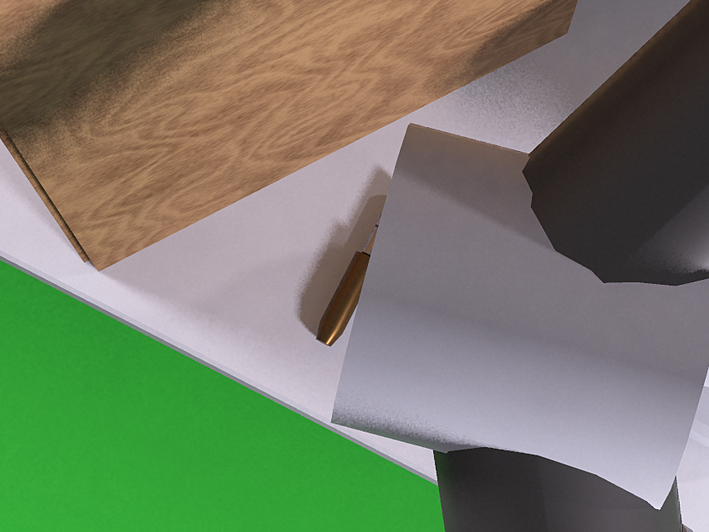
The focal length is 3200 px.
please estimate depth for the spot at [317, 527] 193.7 cm
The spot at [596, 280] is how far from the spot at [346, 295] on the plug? 46.2 cm
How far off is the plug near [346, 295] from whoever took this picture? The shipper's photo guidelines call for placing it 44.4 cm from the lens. 130.7 cm
